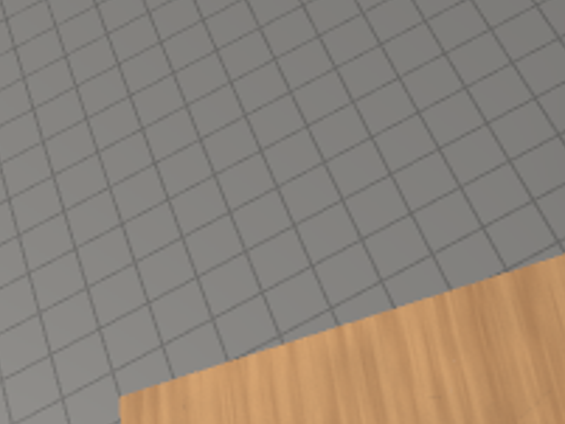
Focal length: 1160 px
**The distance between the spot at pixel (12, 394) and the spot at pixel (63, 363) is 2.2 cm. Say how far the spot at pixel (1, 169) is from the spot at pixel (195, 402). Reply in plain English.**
From the spot at pixel (1, 169) to the spot at pixel (195, 402) it is 16 cm.

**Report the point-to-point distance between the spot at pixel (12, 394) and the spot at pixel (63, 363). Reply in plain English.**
The segment joining the spot at pixel (12, 394) and the spot at pixel (63, 363) has a length of 2.2 cm.

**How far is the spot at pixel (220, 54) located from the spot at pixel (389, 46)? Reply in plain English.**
The distance from the spot at pixel (220, 54) to the spot at pixel (389, 46) is 7.7 cm.

